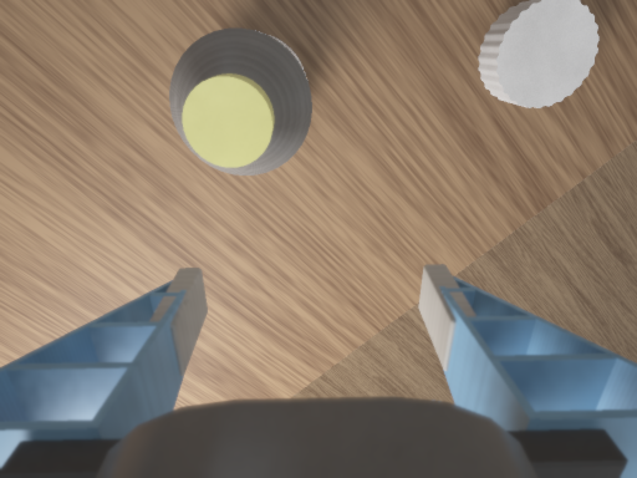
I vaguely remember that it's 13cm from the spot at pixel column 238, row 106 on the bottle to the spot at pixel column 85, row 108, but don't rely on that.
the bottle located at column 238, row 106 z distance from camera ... 13.4cm
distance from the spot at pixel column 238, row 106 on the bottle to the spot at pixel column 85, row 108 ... 17.3cm
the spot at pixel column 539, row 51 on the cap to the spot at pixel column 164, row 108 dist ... 22.5cm
